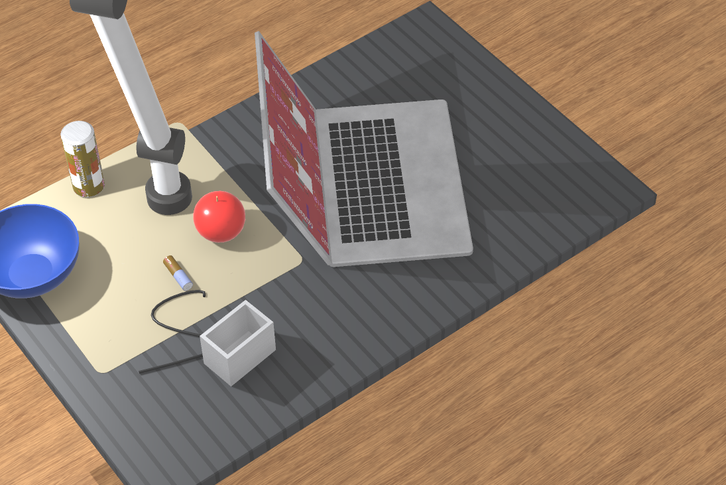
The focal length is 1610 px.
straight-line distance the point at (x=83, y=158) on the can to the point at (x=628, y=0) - 1.77 m
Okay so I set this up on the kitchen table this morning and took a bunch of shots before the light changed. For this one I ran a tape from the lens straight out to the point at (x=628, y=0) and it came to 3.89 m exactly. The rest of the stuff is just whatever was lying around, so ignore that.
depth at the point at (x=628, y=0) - 3.89 m
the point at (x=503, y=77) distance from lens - 2.81 m
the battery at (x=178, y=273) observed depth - 2.52 m
